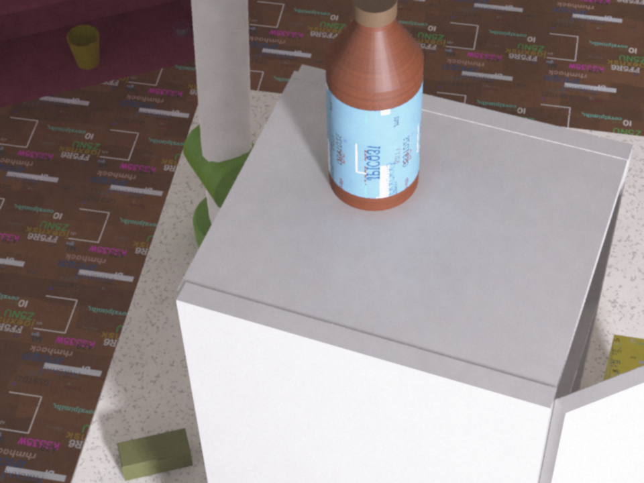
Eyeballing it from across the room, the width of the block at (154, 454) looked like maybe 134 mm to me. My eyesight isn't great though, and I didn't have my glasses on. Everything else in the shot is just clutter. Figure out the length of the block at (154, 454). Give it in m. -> 0.075 m
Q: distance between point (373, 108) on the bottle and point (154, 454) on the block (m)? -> 0.691 m
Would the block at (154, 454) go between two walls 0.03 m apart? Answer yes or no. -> No
